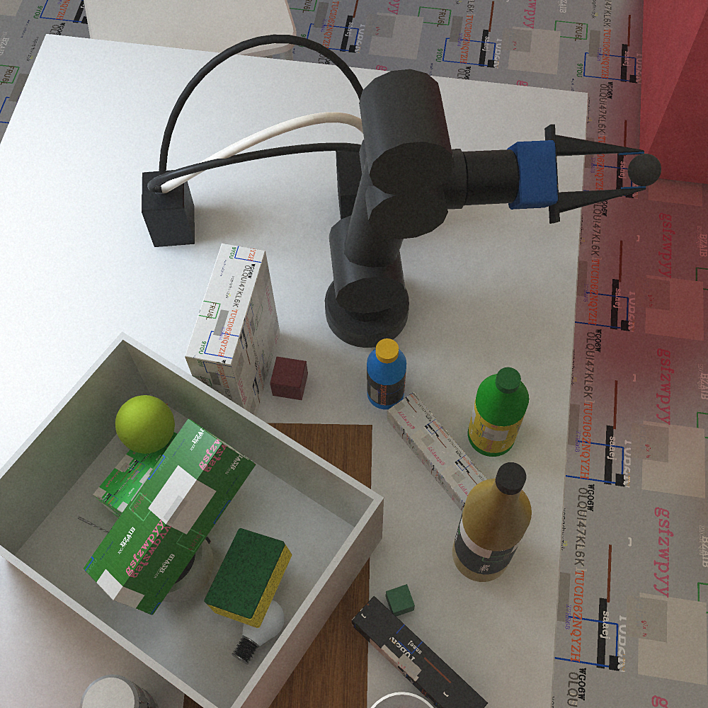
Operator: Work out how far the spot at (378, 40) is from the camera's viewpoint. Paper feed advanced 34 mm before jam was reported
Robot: 2653 mm.
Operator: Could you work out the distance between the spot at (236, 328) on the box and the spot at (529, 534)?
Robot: 475 mm.
